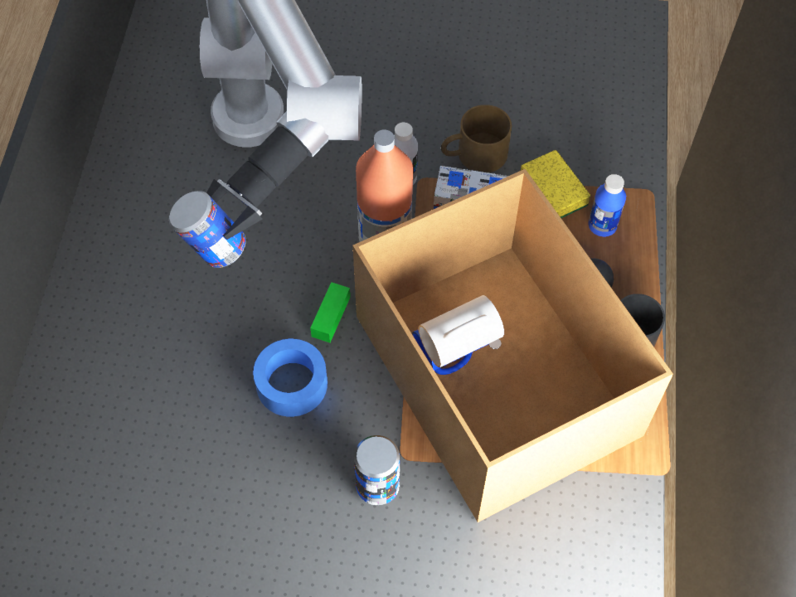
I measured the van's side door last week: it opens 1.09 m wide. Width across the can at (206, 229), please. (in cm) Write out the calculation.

Distance ≈ 175.4 cm
Edge pixels: (191, 246), (225, 212)
Size in pixels = √((225 − 191)² + (246 − 212)²) = 48 px
Focal length ≈ 1170 px
Actual size = distance × size in pixels ÷ focal length = 175.4 × 48 ÷ 1170 = 7.2 cm
